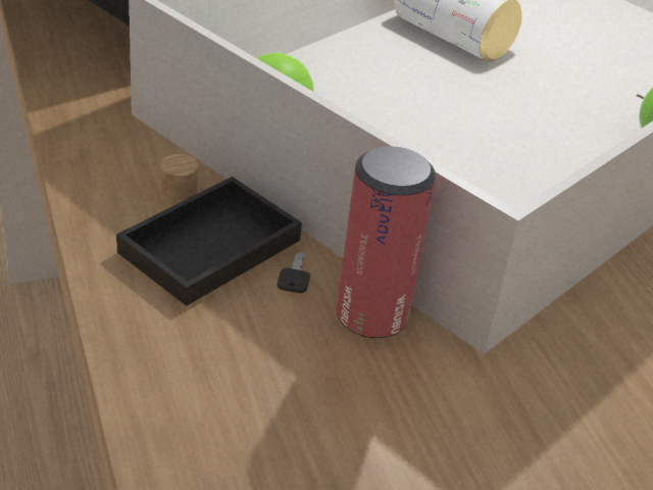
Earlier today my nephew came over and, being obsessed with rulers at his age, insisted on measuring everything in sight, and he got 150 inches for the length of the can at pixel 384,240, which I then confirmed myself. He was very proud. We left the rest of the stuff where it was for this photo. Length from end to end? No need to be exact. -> 150 inches can't be right. It looks like about 5 inches.
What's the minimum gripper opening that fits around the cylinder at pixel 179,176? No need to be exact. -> 1 inch
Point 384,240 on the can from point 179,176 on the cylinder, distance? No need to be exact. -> 9 inches
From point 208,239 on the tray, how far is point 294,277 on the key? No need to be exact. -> 3 inches
